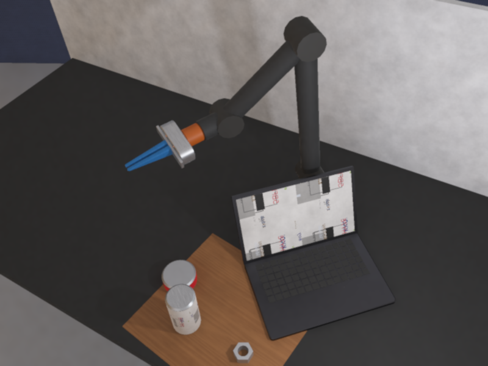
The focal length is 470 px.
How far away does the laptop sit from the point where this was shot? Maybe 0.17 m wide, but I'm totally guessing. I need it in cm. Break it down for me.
Actual size ~ 31.5 cm
Endpoints: (246, 270), (359, 235)
Size in the image = sqrt((359 - 246)**2 + (270 - 235)**2) = 118 px
Depth = focal length * actual size / size in the image = 470 * 31.5 / 118 = 125.5 cm
